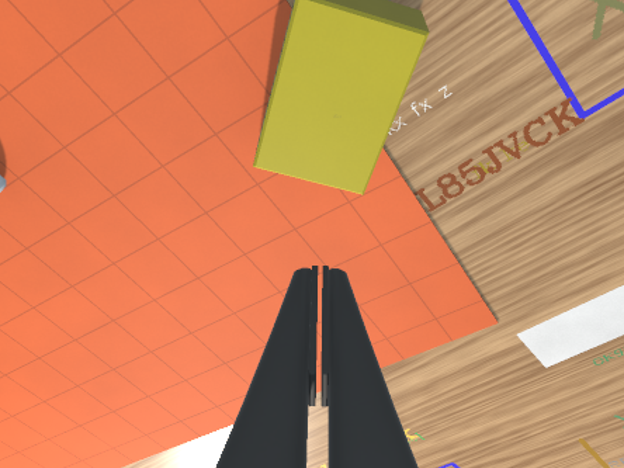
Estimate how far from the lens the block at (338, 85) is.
15.6 centimetres.
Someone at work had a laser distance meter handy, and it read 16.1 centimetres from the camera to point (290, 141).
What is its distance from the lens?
16.1 centimetres.
